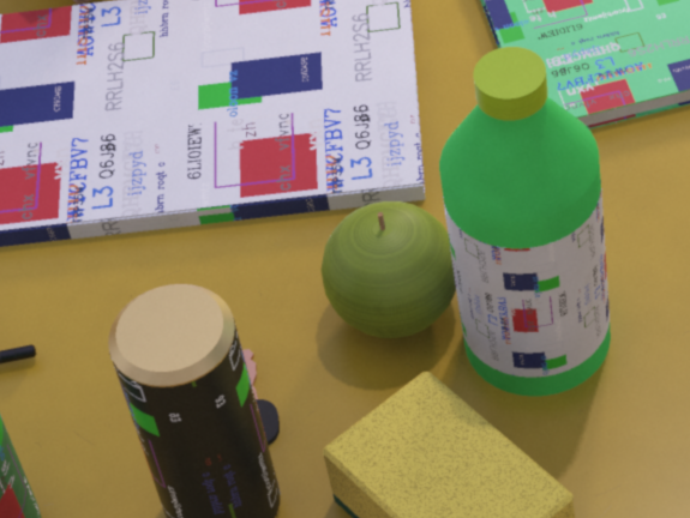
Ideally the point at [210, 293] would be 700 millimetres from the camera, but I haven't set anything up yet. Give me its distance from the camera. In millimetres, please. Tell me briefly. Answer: The depth at the point at [210, 293] is 940 millimetres.
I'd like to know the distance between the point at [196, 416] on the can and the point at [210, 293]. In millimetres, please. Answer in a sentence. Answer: The Euclidean distance from the point at [196, 416] on the can to the point at [210, 293] measures 52 millimetres.
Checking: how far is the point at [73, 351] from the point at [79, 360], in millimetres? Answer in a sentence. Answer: Measured in 3D, the distance from the point at [73, 351] to the point at [79, 360] is 6 millimetres.
